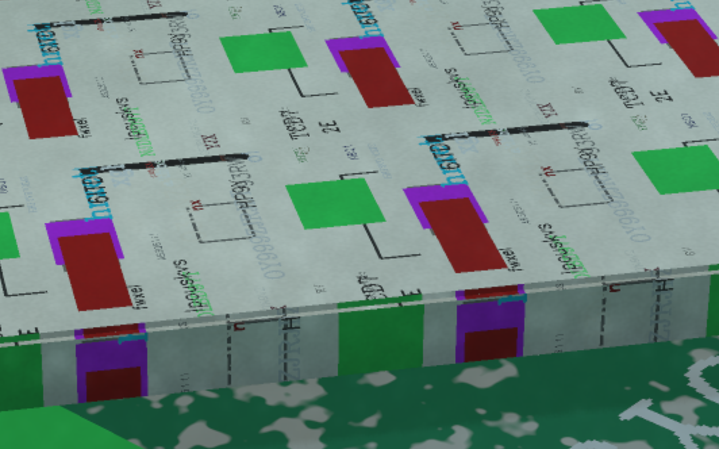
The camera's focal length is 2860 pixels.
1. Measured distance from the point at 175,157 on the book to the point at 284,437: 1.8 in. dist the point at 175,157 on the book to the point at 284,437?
1.8 in
